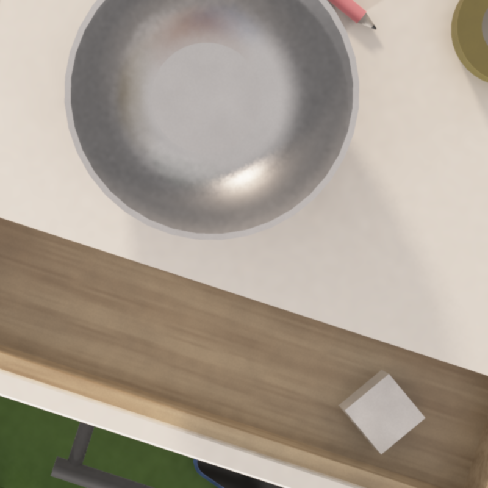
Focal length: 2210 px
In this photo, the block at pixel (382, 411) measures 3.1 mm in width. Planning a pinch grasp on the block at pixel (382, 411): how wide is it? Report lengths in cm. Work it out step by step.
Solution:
3.1 mm can't be right, so I'll go by the picture.
Depth ≈ 117.3 cm
Edges: (359, 430), (404, 393)
Span in the image = sqrt((404 - 359)^2 + (430 - 393)^2) = 58 px
Physical span = depth * span in the image / focal length = 117.3 * 58 / 2210 = 3.1 cm
